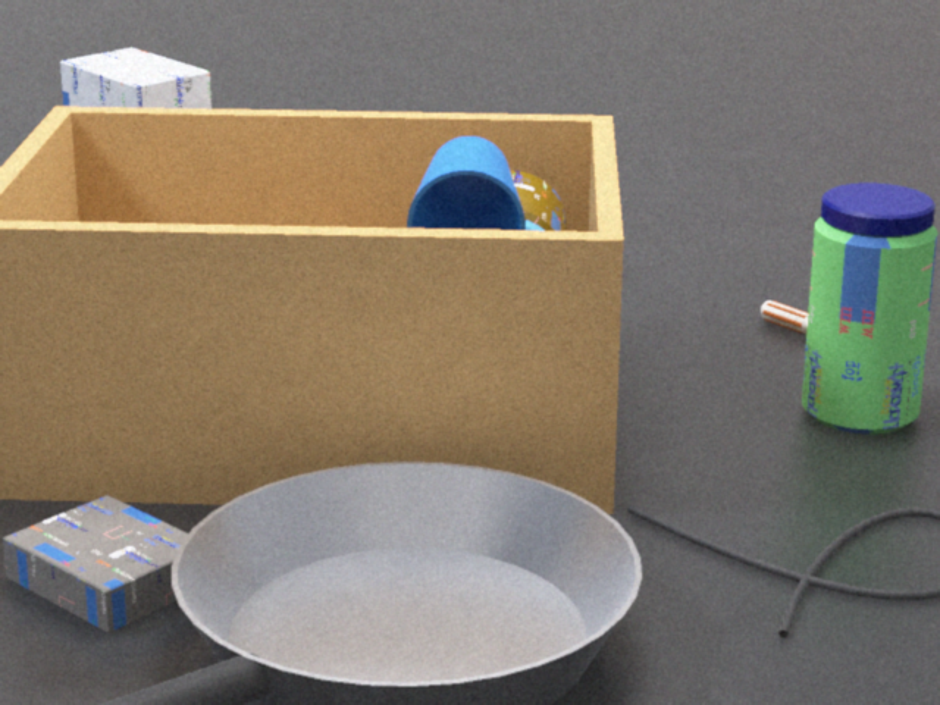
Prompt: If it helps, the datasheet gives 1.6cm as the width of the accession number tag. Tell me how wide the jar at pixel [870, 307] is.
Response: 7.4cm

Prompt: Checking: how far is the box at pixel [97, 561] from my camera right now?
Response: 106.4cm

